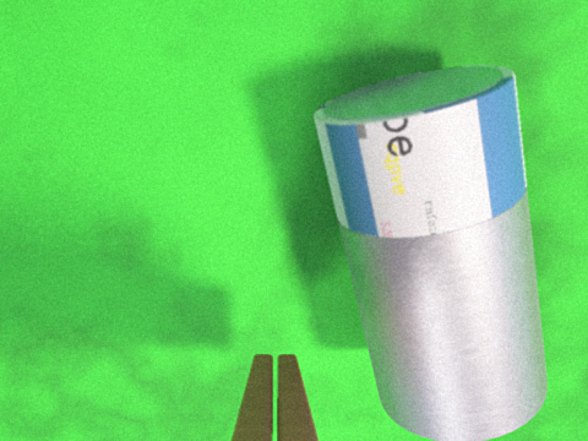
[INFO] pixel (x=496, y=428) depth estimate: 106 mm
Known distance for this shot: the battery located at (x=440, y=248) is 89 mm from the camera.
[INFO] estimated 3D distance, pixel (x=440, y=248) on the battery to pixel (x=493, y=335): 18 mm
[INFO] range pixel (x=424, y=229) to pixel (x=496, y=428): 39 mm
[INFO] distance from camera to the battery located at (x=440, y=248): 89 mm
